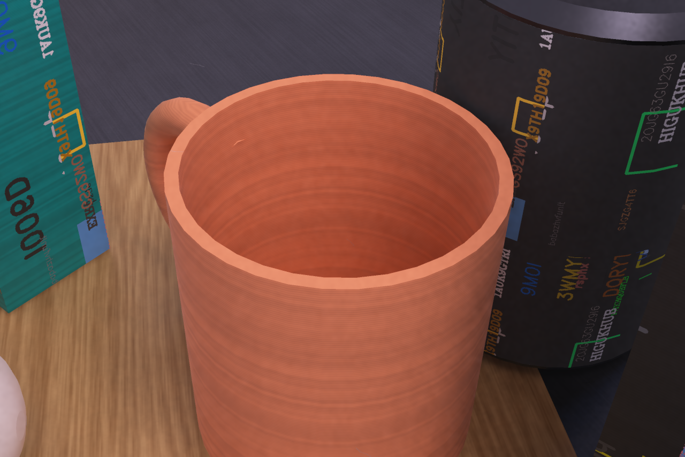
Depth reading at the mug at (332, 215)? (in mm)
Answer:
243 millimetres
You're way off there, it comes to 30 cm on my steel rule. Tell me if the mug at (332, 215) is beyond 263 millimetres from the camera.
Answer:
Yes
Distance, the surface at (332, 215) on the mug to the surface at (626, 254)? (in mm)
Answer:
96 millimetres
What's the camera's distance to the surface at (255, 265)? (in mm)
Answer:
205 millimetres
